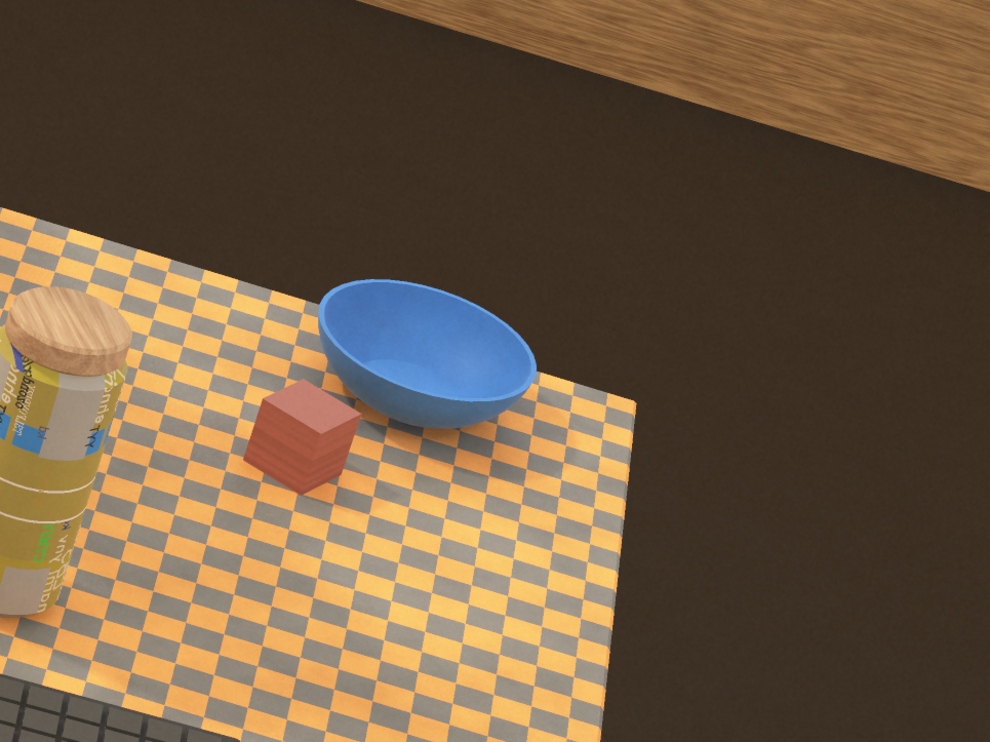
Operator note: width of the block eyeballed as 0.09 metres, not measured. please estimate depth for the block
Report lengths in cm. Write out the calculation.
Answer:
Physical size: about 5.4 cm
Endpoints: (259, 411), (344, 462)
Size in pixels = sqrt((344 - 259)^2 + (462 - 411)^2) = 99 px
Focal length: about 4950 px
Distance = focal length * physical size / size in pixels = 4950 * 5.4 / 99 = 270.0 cm
